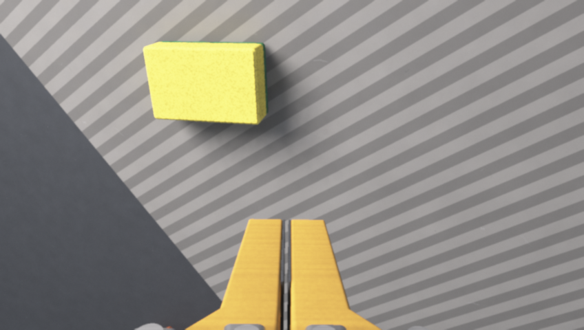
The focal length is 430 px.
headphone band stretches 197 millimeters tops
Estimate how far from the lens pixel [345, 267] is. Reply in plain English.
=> In camera coordinates, pixel [345, 267] has a depth of 460 millimeters.
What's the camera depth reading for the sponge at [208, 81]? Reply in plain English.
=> Seen from the camera, the sponge at [208, 81] lies at a depth of 369 millimeters.
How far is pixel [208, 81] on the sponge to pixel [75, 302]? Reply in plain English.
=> Going straight from pixel [208, 81] on the sponge to pixel [75, 302] covers 2018 millimeters.
